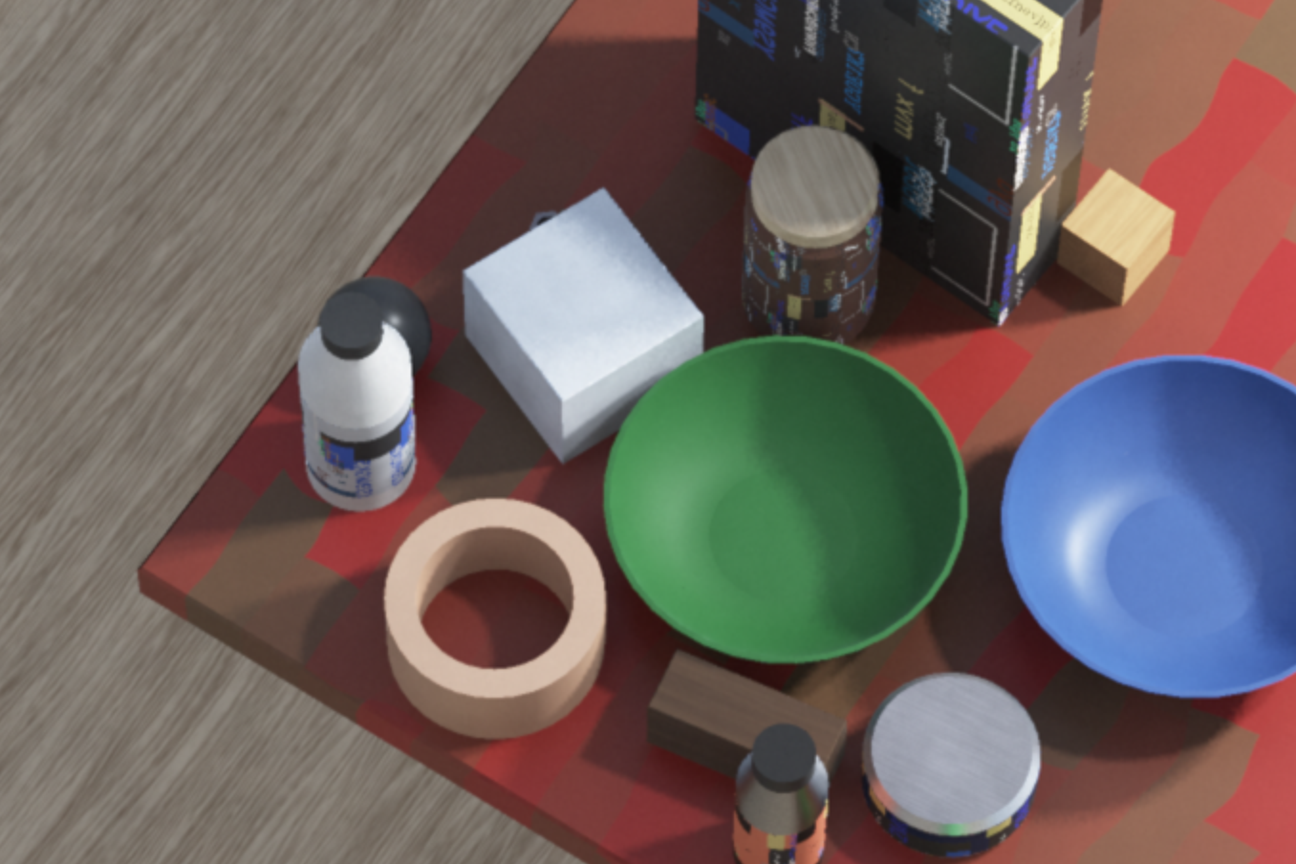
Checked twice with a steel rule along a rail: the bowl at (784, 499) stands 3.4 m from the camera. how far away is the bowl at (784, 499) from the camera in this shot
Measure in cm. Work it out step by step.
Depth ≈ 340.0 cm (as stated)
No estimate is needed, so the answer is 340.0 cm.
